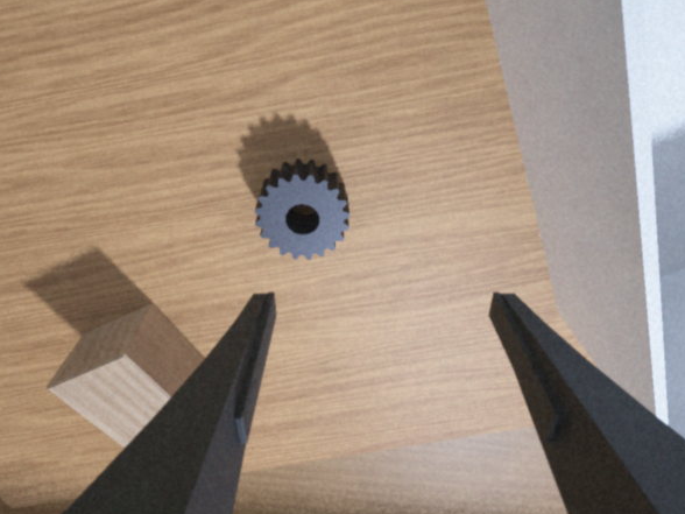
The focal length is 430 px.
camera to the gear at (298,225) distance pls Depth: 18.9 cm.
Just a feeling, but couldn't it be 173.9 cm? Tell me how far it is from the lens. 18.9 cm or so.
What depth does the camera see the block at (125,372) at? The camera is 19.6 cm from the block at (125,372).
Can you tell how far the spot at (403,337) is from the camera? Maybe 24.1 cm.
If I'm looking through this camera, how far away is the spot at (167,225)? Estimated at 19.9 cm.
